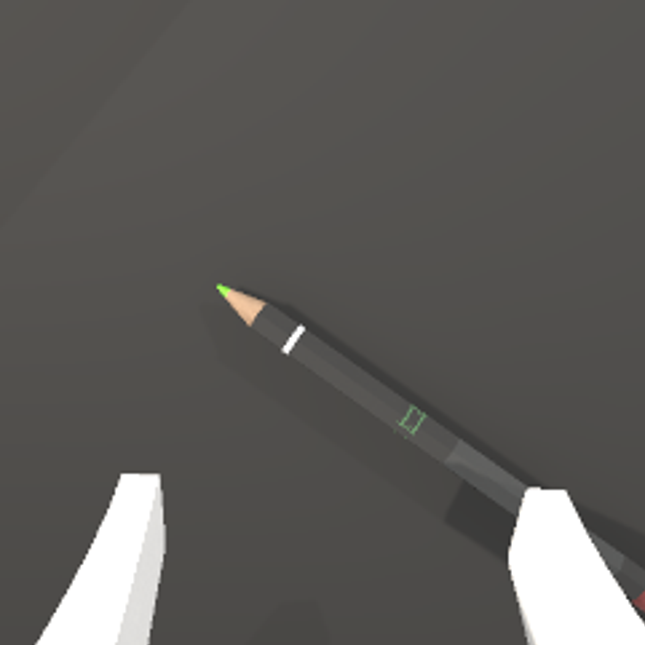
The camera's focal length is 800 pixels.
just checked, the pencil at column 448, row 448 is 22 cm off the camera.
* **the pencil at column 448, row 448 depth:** 22 cm.
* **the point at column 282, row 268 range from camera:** 23 cm.
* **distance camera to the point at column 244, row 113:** 22 cm.
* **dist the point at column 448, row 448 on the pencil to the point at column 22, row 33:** 17 cm.
